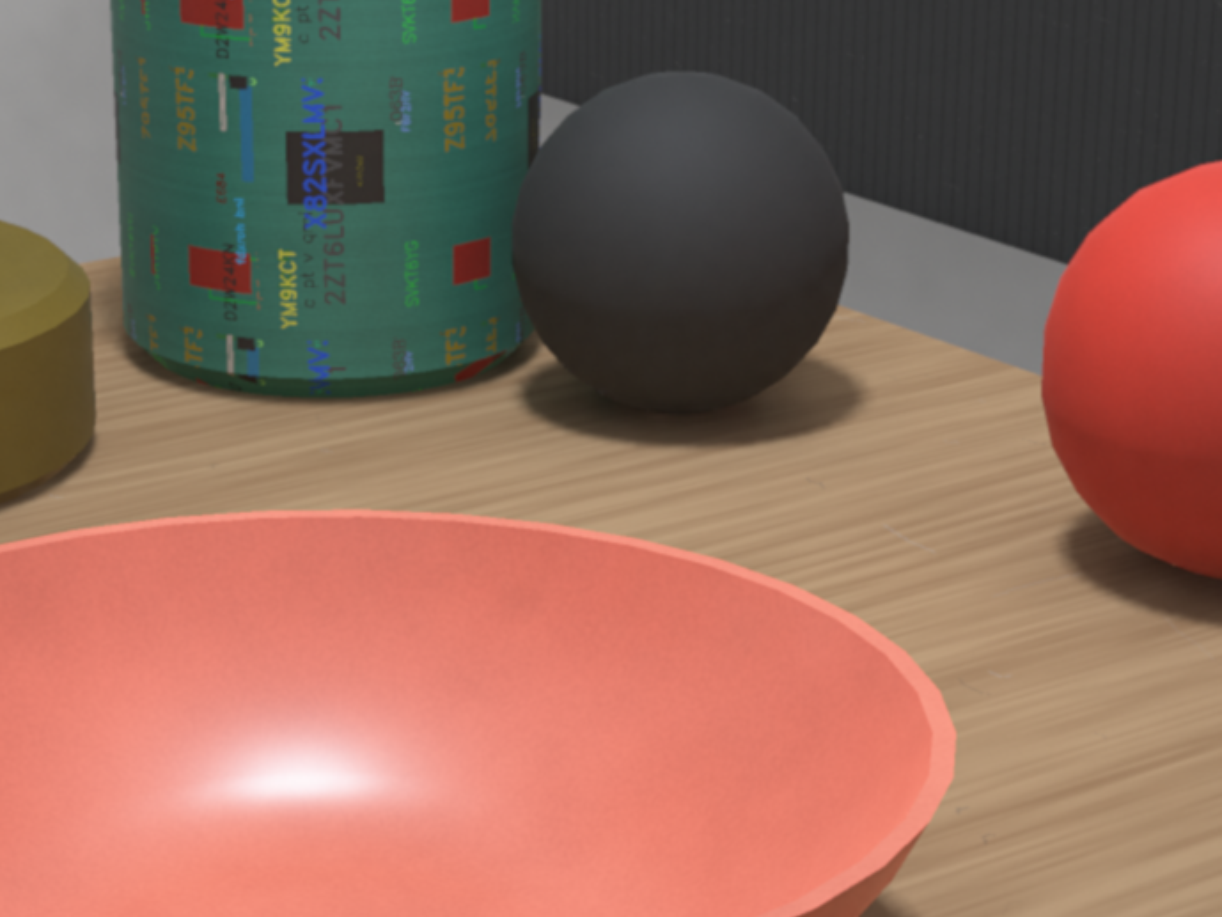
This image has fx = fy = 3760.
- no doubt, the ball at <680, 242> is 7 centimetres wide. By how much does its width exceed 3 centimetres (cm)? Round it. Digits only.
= 4
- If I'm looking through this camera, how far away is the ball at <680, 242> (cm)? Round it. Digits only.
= 76
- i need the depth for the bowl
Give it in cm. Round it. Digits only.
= 59
